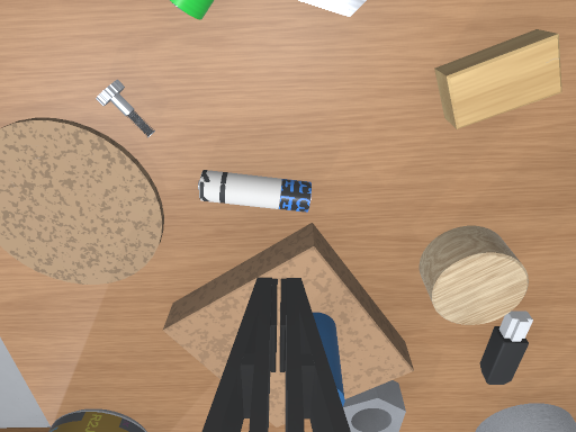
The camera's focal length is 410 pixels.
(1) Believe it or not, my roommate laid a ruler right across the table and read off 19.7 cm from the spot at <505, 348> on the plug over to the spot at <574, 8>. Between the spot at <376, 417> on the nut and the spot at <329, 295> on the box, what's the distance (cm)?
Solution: 13.9 cm.
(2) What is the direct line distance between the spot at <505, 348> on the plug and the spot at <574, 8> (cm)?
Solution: 19.7 cm.
